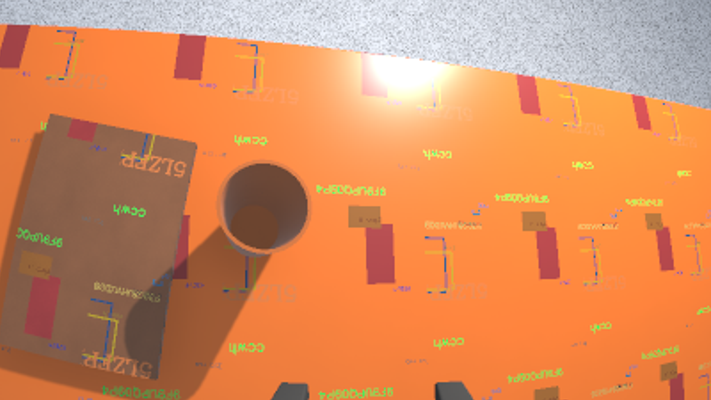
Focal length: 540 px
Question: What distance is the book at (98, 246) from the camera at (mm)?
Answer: 406

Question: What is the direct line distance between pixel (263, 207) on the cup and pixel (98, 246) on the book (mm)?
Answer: 146

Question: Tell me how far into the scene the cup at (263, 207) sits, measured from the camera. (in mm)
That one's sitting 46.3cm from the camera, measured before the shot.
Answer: 463

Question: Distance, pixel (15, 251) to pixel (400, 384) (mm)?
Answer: 350

